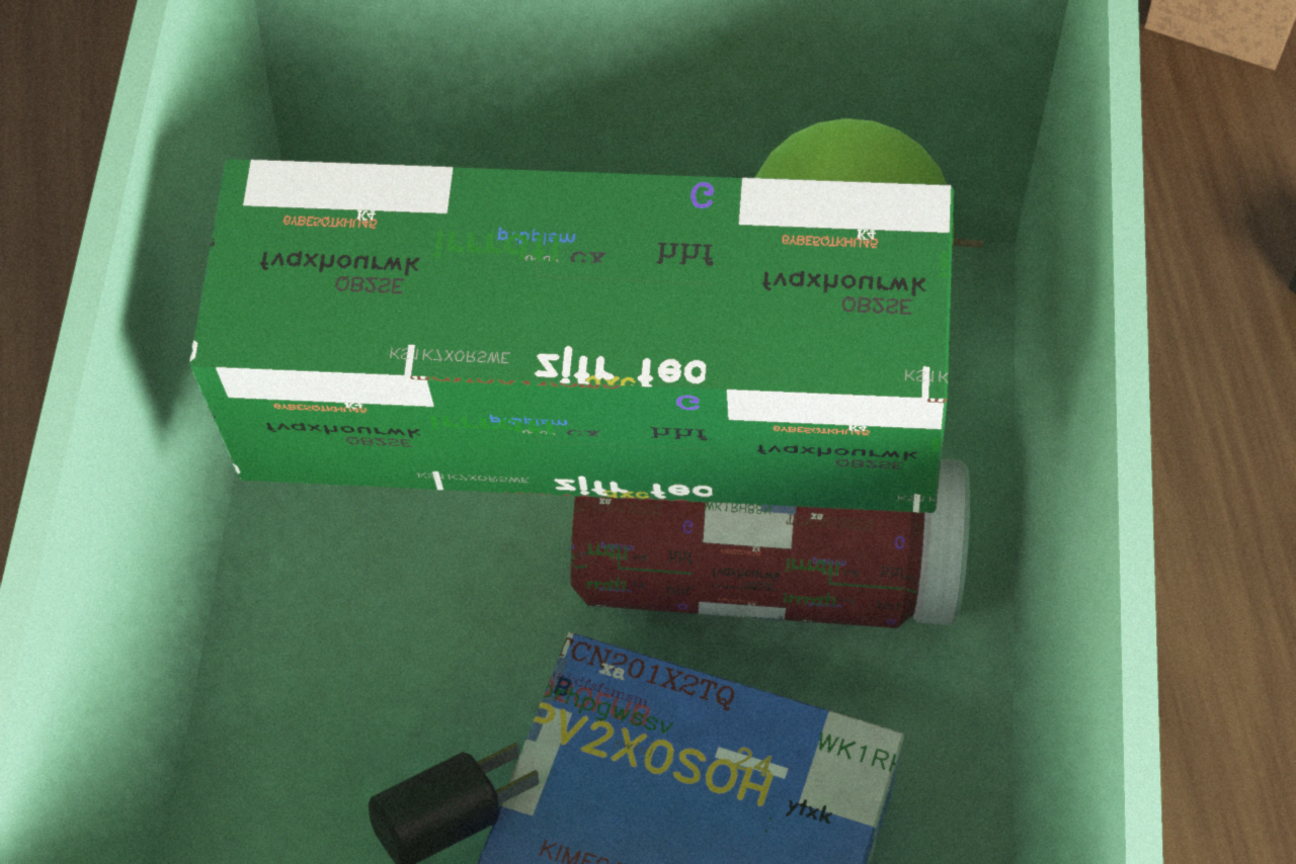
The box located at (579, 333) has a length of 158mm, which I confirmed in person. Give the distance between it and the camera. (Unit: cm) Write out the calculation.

Real size ≈ 15.8 cm (as stated)
Edges: (197, 321), (948, 349)
Size in the image = √((948 − 197)² + (349 − 321)²) = 752 px
Focal length ≈ 2670 px
Distance from the camera = focal length × real size ÷ size in the image = 2670 × 15.8 ÷ 752 = 56.1 cm
